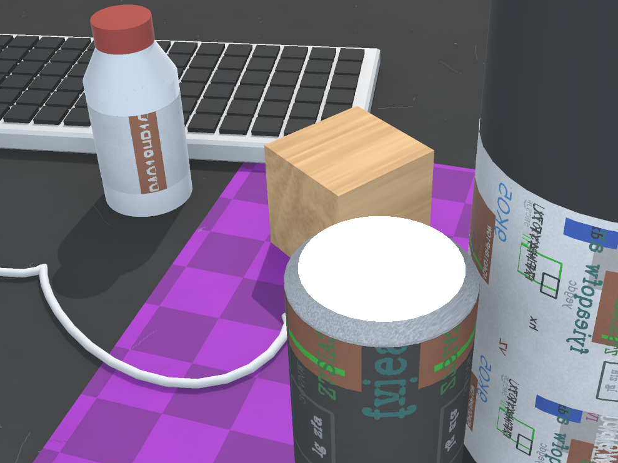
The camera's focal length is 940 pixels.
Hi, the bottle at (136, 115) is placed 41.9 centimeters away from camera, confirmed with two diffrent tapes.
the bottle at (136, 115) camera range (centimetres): 41.9
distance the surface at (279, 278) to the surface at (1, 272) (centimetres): 12.4
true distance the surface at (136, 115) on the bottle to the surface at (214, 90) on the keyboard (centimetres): 10.7
